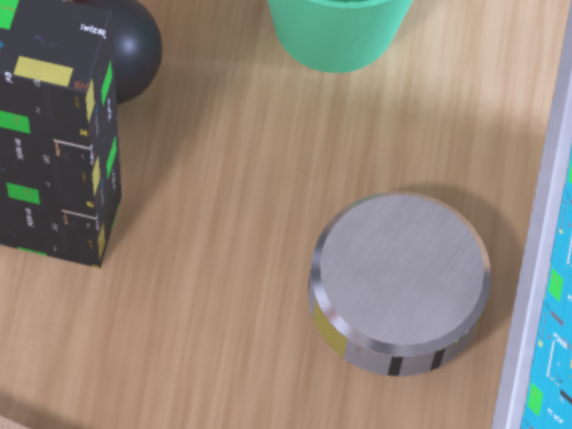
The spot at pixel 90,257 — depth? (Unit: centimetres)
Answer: approx. 106.2 cm
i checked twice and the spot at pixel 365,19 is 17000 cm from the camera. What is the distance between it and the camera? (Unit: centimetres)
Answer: 17000 cm can't be right. It looks like about 105.6 cm.
